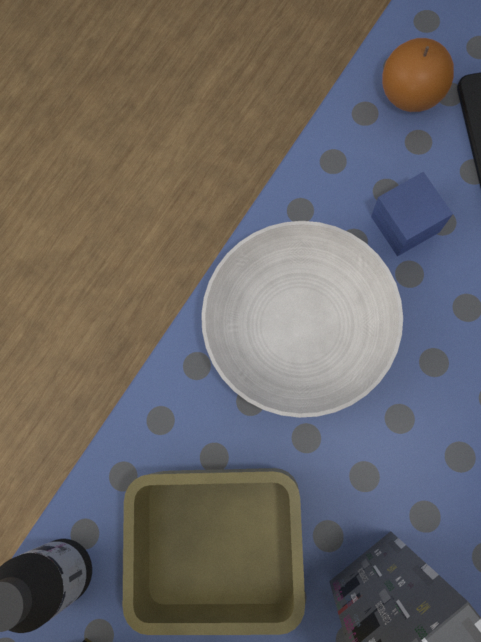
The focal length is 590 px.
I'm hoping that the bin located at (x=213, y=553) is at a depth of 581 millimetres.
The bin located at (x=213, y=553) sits 467 millimetres from the camera.
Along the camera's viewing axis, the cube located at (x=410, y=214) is 468 millimetres out.
